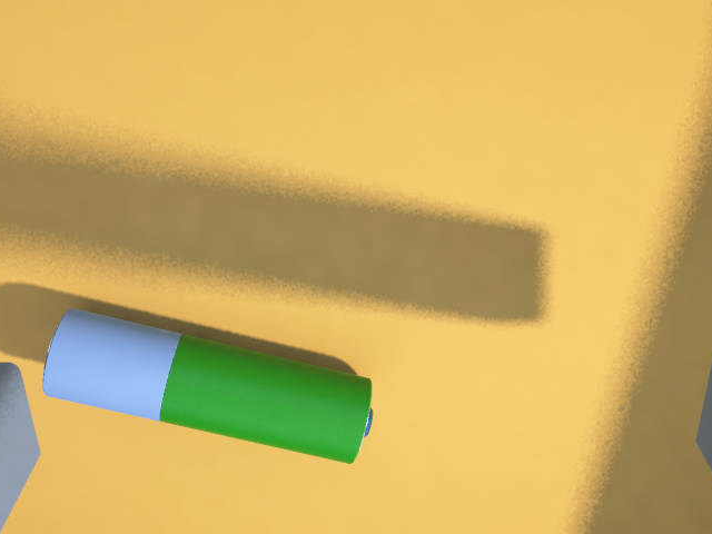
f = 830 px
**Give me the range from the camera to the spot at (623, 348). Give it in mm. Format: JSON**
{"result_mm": 139}

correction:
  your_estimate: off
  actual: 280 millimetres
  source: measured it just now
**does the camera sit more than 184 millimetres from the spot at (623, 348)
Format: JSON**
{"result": true}

